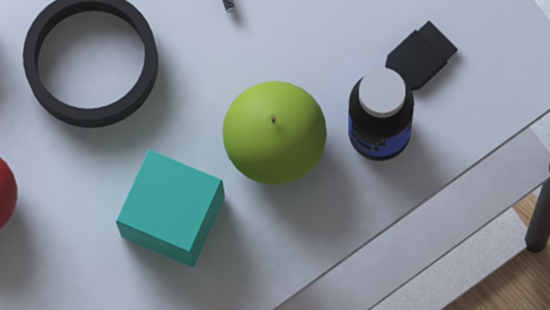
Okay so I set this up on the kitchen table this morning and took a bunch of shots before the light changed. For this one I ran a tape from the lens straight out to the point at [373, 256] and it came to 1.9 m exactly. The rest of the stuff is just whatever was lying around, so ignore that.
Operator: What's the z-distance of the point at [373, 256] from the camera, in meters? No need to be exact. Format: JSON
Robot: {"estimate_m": 1.9}
